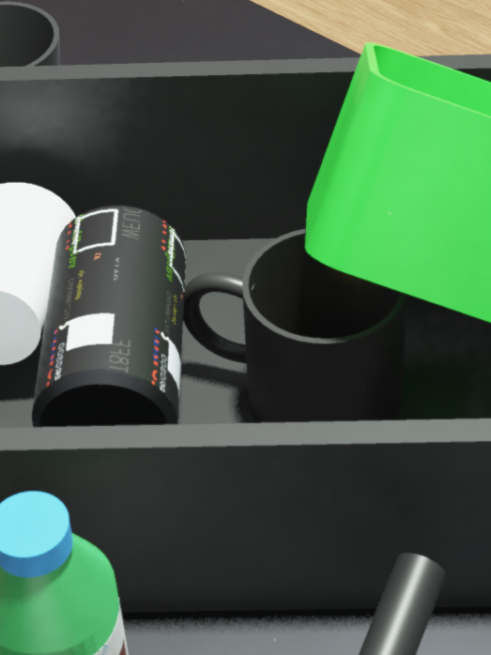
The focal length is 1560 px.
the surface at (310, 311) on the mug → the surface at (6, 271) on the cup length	0.158 m
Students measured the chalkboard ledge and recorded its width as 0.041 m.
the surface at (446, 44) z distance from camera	2.28 m
